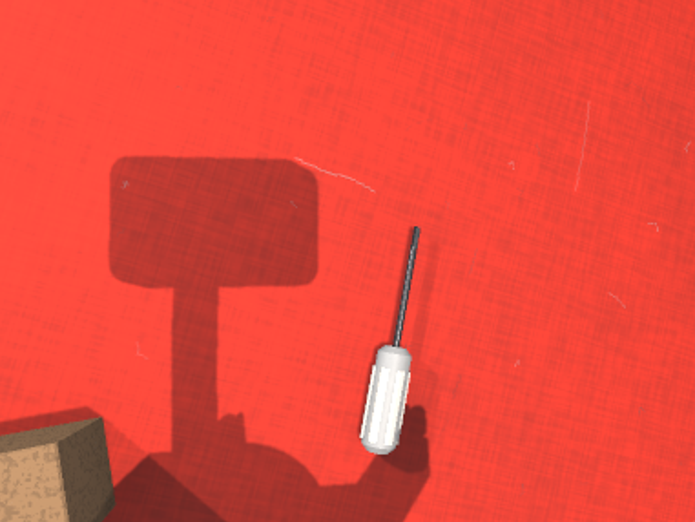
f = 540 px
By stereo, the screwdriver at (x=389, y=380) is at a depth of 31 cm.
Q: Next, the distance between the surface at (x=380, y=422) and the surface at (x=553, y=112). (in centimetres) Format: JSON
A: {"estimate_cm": 24}
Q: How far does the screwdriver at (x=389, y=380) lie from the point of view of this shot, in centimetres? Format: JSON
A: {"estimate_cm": 31}
